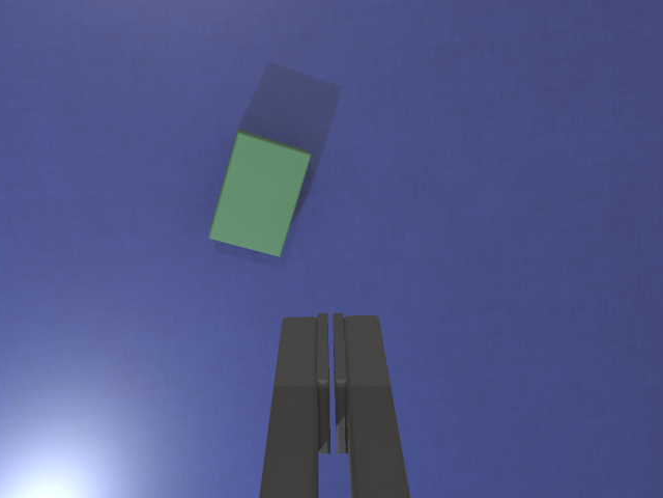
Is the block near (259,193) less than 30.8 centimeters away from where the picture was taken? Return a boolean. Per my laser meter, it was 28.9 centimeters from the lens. true
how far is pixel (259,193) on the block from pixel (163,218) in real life I get 5.4 centimeters.
